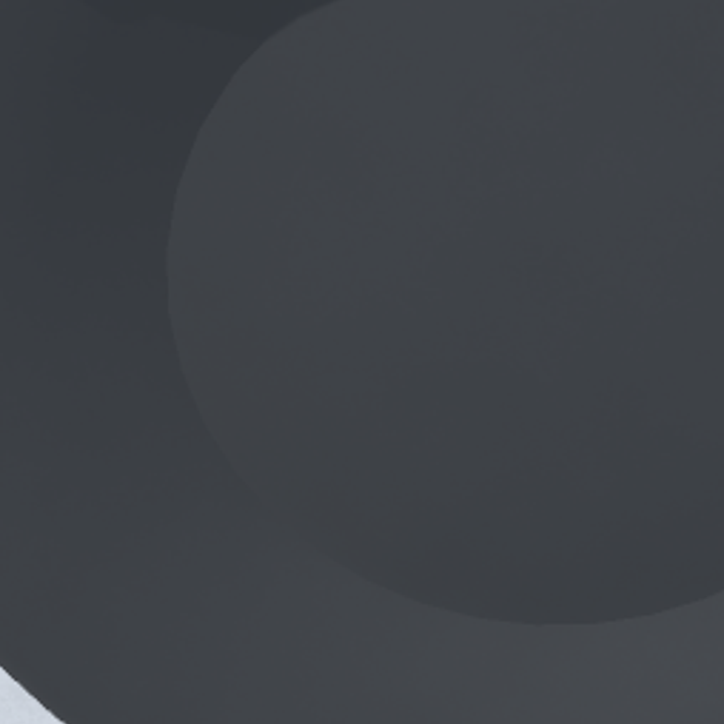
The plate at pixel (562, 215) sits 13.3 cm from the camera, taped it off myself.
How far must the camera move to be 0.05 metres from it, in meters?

Going by the figure you gave, it's 0.083 metres.

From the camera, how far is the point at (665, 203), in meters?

The depth is 0.13 metres.

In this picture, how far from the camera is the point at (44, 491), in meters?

Depth: 0.151 metres.

